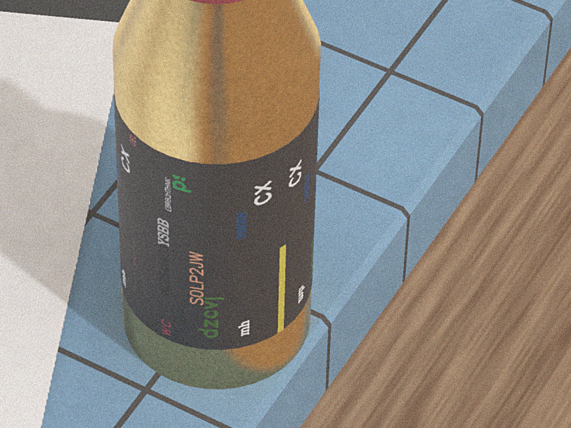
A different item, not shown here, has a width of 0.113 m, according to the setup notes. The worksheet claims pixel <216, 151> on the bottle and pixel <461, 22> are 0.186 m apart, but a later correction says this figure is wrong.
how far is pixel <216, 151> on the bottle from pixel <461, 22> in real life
roughly 0.162 m

